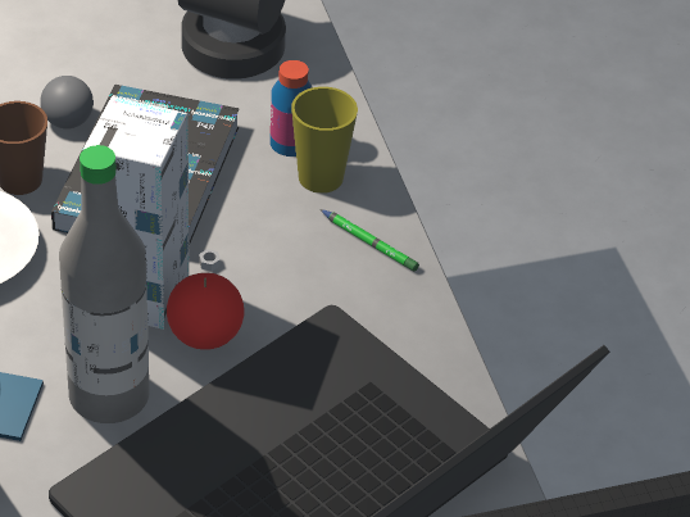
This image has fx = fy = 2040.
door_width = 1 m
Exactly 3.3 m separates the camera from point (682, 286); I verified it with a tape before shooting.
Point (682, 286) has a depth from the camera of 3.3 m.
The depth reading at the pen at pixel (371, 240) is 2.08 m.
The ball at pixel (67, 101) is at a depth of 2.15 m.
